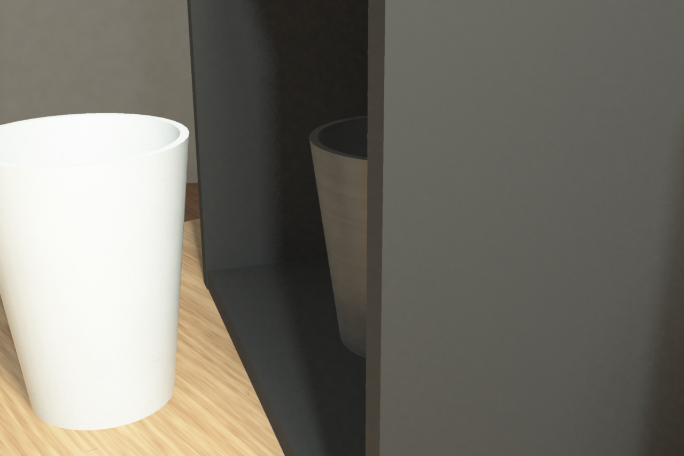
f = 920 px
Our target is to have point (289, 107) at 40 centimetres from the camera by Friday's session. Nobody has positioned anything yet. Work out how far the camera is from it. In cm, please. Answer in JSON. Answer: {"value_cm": 41.8}
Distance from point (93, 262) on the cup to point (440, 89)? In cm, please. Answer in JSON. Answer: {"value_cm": 15.5}
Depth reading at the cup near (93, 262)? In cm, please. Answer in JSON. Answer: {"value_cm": 29.2}
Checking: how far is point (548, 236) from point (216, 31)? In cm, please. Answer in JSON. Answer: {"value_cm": 23.9}
